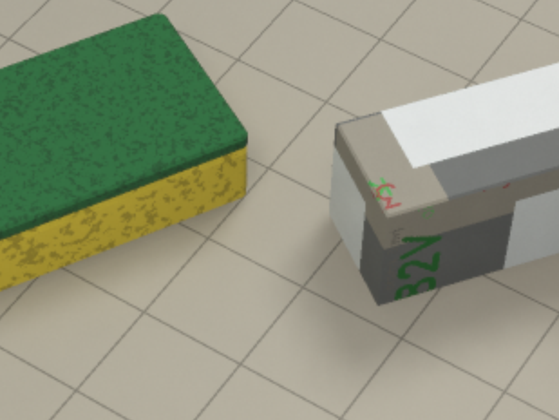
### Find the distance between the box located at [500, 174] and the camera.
637 millimeters

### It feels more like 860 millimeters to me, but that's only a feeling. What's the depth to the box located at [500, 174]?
637 millimeters

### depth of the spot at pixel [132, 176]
651 millimeters

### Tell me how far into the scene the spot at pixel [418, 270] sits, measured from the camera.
653 millimeters

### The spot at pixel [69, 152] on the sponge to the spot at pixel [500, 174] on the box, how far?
138 millimeters

